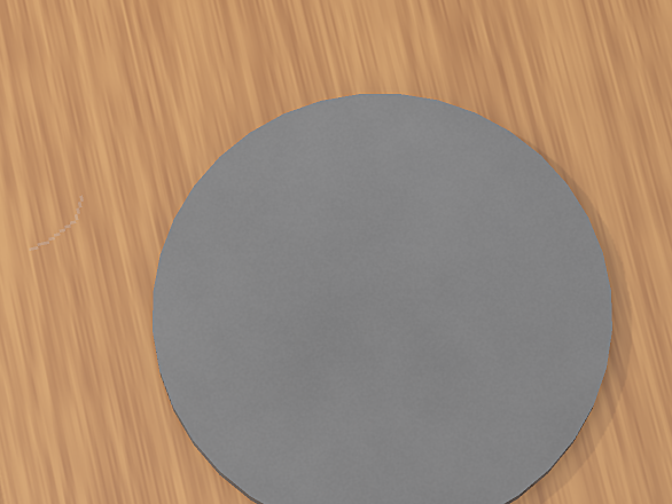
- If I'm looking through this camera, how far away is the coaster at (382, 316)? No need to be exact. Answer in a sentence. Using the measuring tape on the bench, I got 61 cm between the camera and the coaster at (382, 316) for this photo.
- It's 61 cm.
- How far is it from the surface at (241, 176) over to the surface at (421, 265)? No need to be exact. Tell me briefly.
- 4 cm
